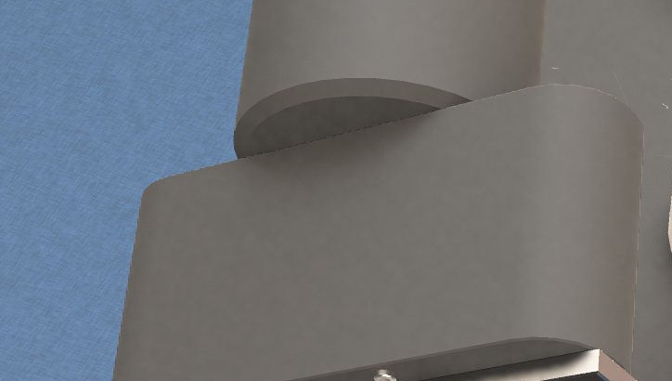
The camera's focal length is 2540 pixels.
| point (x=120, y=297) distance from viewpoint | 242.1 centimetres |
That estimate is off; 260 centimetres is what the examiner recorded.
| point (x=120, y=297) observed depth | 260 centimetres |
